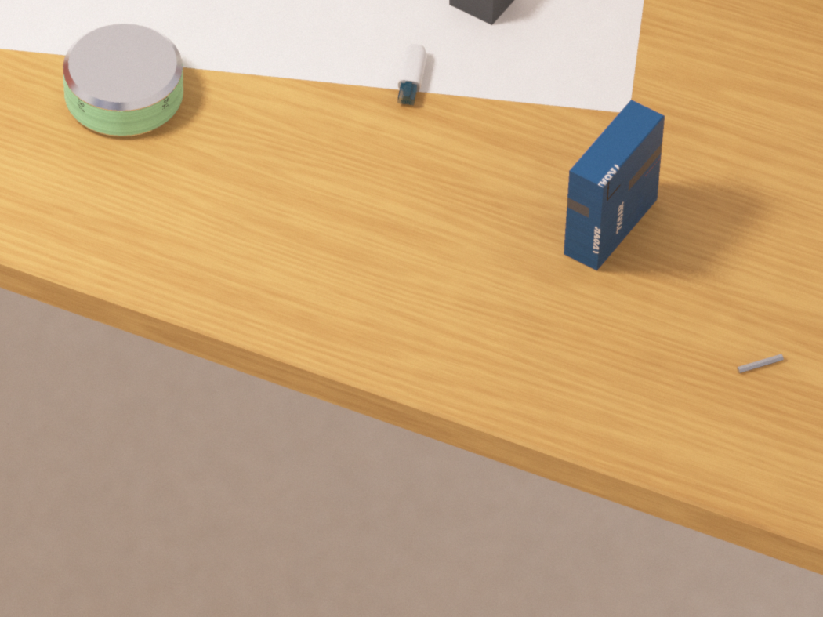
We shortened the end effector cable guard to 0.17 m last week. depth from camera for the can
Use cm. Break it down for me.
Actual size ≈ 8.4 cm
Opposite edges: (63, 79), (182, 79)
Size in the image = 182 - 63 = 119 px
Focal length ≈ 4520 px
Distance from the camera = focal length * actual size / size in the image = 4520 * 8.4 / 119 = 319.1 cm
